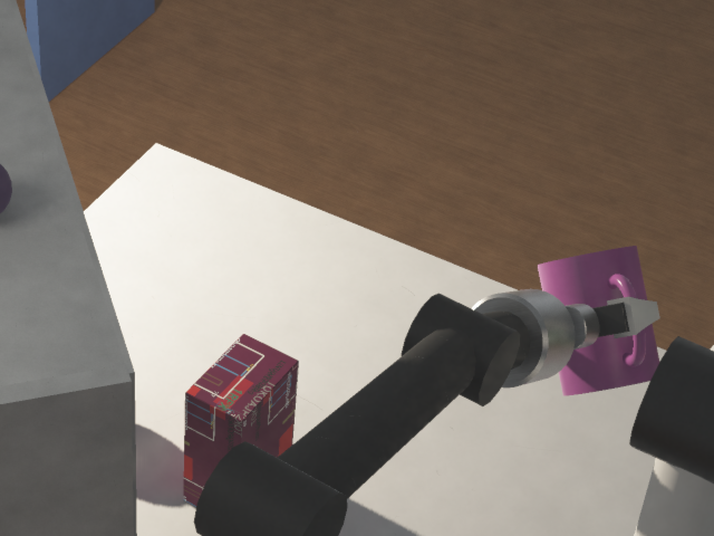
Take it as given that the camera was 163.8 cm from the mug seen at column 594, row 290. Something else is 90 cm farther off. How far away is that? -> That comes to 253.8 cm.
